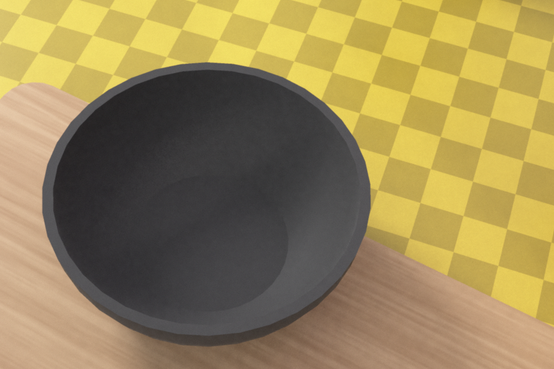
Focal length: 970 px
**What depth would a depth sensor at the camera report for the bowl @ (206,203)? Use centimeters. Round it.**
30

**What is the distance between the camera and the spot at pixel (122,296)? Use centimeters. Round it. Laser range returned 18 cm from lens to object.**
18

